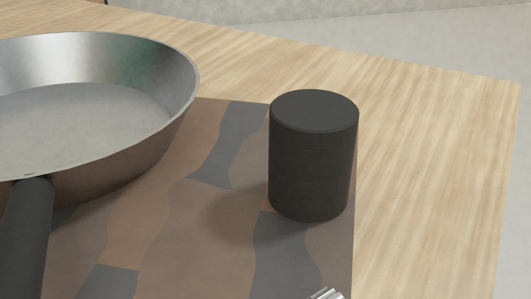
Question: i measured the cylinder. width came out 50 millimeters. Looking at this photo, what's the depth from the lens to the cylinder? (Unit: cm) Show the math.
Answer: Physical size = 5.0 cm, as given
Opposite edges: (268, 154), (353, 157)
Apparent size = sqrt((353 - 268)**2 + (157 - 154)**2) = 85 px
Focal length ~ 470 px
Depth = focal length * physical size / apparent size = 470 * 5.0 / 85 = 27.6 cm
